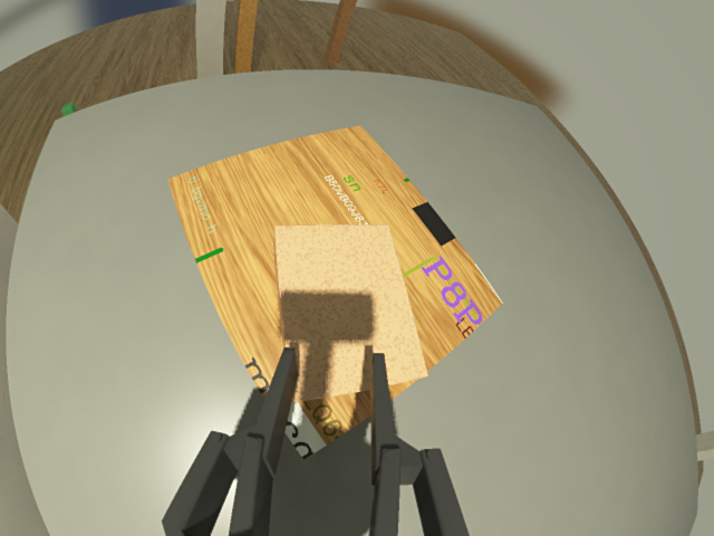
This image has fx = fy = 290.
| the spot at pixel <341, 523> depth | 14 centimetres |
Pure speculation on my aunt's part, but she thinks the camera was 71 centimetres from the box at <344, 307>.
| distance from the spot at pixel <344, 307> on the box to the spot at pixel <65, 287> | 23 centimetres |
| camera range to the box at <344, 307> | 19 centimetres |
